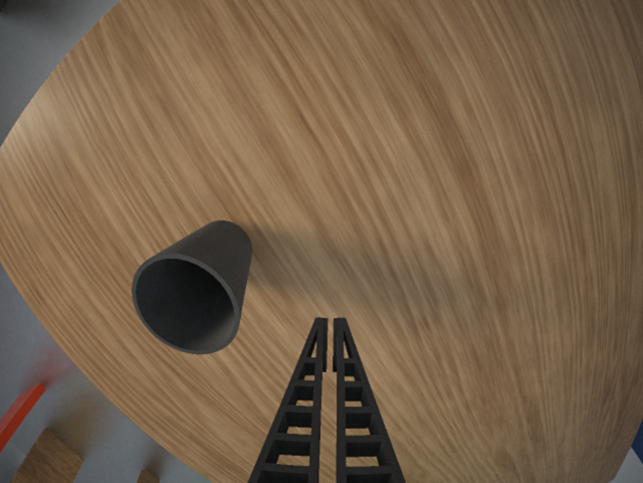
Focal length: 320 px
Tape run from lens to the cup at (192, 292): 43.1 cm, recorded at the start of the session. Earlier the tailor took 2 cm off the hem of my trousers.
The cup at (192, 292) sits 43.1 cm from the camera.
